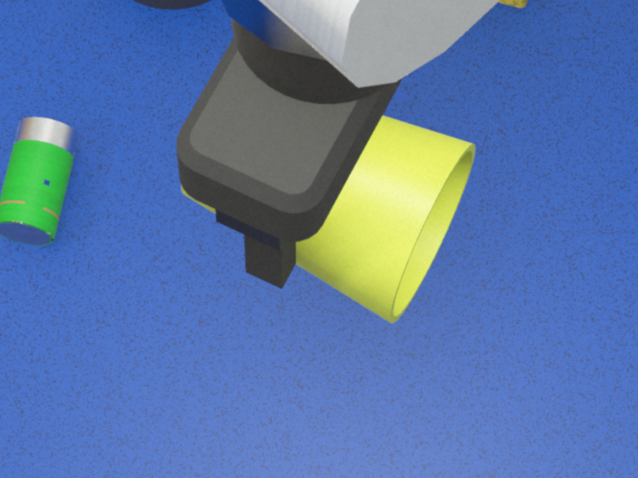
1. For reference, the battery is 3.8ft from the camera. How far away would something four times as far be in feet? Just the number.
15.2
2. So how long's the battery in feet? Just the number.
0.2
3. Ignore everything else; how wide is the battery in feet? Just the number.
0.1
